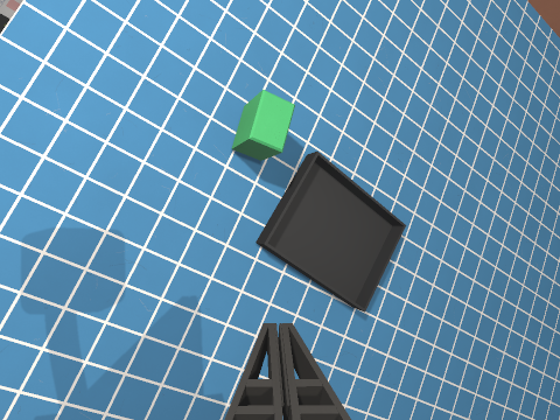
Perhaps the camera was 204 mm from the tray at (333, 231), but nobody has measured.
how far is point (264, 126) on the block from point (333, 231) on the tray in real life Estimated: 112 mm.
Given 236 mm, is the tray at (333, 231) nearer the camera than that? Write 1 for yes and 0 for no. 0
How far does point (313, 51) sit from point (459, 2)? Looks like 196 mm.
